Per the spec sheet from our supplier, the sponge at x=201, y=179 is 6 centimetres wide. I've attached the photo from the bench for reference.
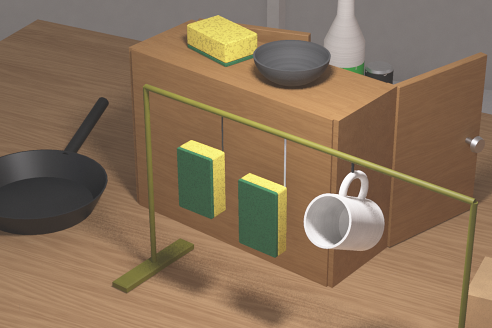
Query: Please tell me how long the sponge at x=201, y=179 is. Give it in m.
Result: 0.09
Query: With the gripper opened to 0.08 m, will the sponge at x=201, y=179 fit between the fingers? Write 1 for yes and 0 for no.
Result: 1
